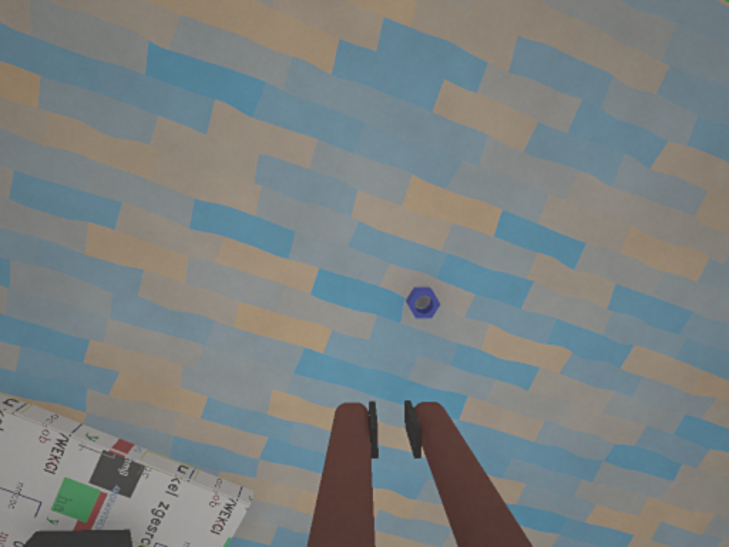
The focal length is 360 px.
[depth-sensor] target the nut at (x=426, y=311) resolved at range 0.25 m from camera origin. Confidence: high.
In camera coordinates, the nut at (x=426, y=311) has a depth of 0.25 m.
